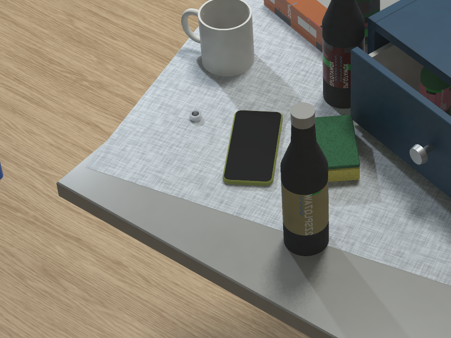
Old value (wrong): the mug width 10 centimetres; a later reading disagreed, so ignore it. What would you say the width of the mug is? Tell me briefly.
For the mug, the width is 8 centimetres.
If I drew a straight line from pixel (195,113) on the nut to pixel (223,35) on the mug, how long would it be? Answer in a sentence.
A straight line from pixel (195,113) on the nut to pixel (223,35) on the mug would be 12 centimetres long.
